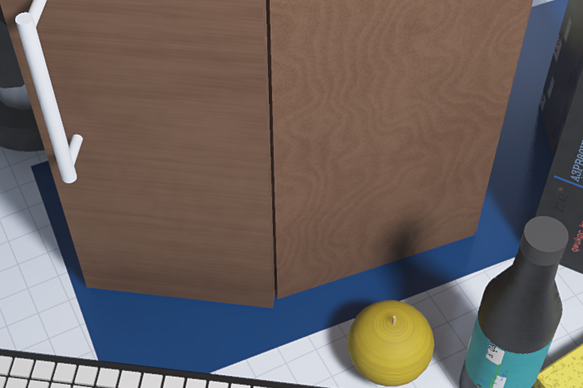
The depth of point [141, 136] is 75.5 cm.
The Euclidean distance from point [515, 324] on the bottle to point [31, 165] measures 52.7 cm.
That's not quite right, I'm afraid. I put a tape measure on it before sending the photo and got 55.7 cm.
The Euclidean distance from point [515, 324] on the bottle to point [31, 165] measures 55.7 cm.
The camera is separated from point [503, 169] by 108.6 cm.
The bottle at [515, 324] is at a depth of 79.5 cm.
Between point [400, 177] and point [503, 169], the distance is 22.2 cm.
